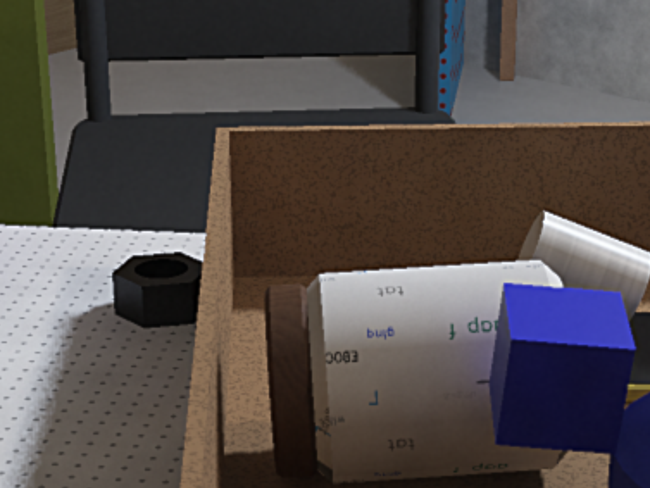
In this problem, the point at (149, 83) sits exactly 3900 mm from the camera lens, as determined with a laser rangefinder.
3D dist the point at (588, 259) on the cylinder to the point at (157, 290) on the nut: 194 mm.
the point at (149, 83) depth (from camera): 3900 mm.
